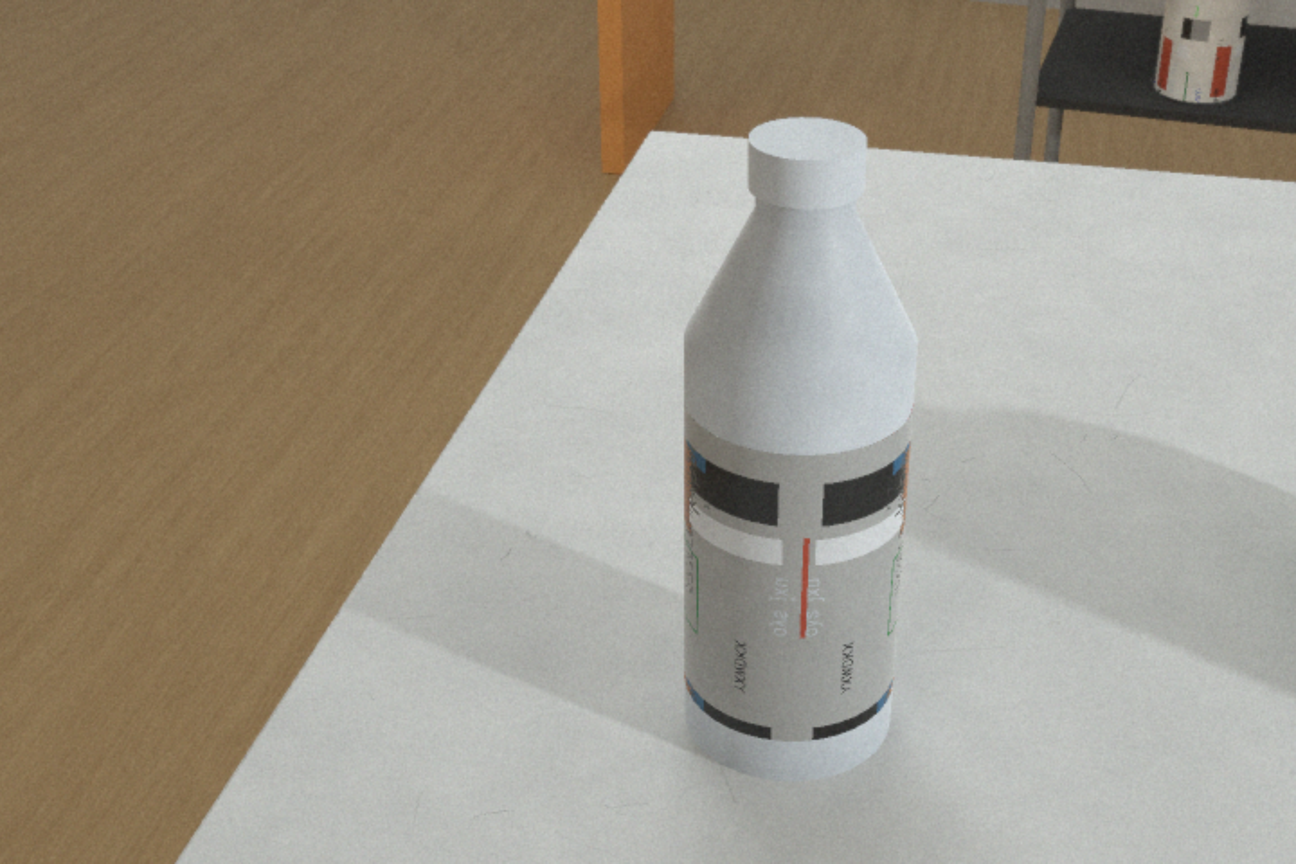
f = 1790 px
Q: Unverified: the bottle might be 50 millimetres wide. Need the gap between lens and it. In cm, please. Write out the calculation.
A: Physical size ≈ 6.1 cm
Opposite edges: (684, 449), (909, 449)
Apparent size = 909 - 684 = 225 px
Depth = focal length * physical size / apparent size = 1790 * 6.1 / 225 = 48.5 cm
